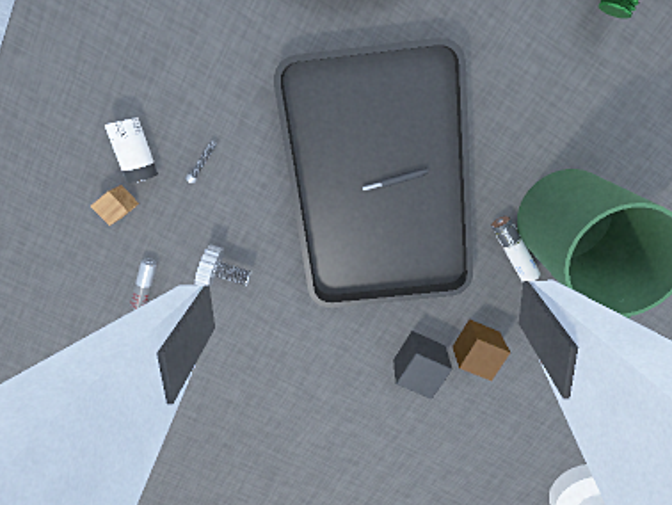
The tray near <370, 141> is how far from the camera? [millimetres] 388 millimeters
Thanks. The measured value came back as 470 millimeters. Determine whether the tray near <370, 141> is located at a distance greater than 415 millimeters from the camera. yep
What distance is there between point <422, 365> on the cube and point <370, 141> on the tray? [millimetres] 257 millimeters
